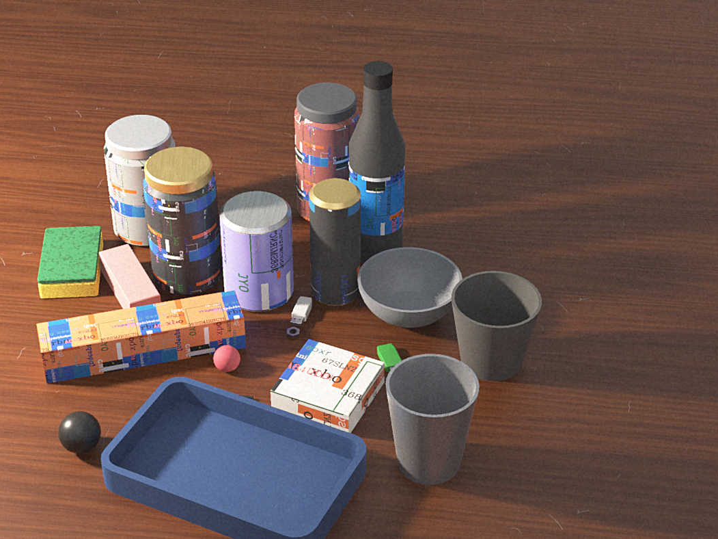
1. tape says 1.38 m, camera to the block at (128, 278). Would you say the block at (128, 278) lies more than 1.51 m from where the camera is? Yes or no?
No
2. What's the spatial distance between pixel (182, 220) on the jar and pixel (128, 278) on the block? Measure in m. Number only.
0.09
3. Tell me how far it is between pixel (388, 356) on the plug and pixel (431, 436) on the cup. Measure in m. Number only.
0.17
